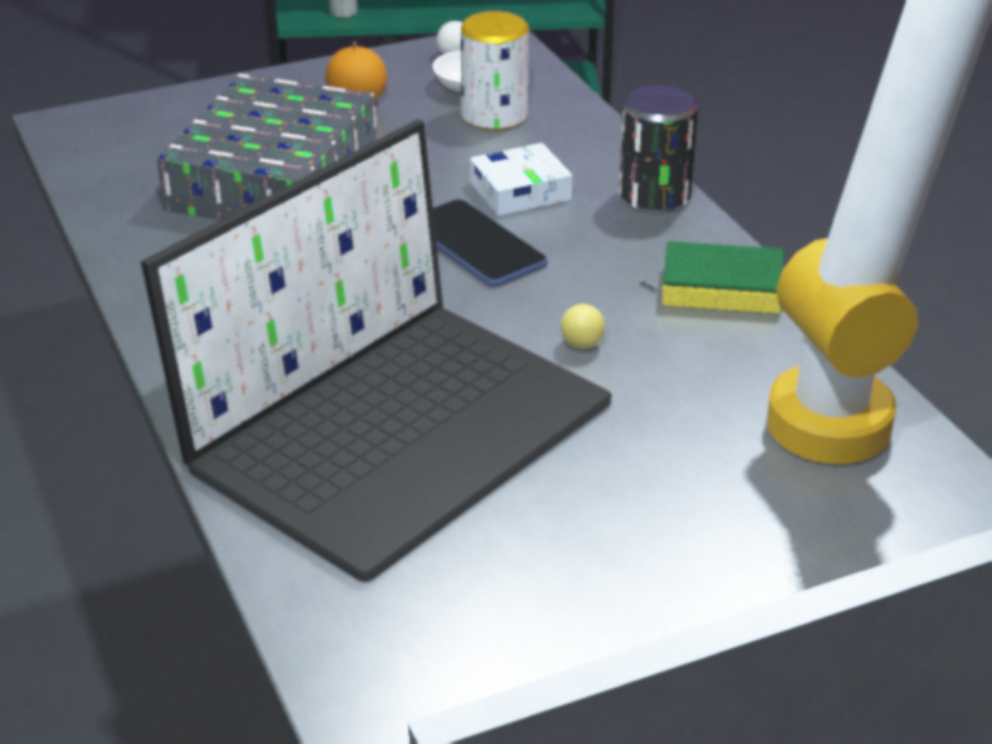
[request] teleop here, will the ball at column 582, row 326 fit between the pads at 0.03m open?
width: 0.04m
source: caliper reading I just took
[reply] No
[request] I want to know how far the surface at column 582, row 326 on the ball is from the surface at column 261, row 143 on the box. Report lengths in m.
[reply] 0.46m
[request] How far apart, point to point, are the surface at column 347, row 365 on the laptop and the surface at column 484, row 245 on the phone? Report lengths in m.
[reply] 0.25m
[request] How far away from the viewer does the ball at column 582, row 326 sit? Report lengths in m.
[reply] 1.63m
